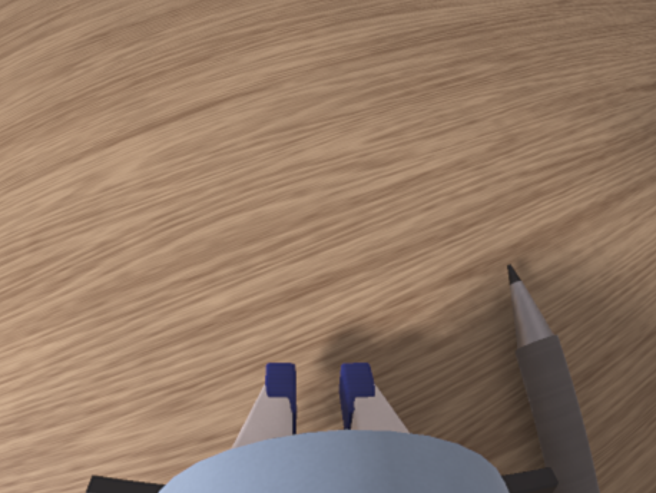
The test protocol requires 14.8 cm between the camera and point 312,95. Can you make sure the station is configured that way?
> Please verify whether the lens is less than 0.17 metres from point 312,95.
no
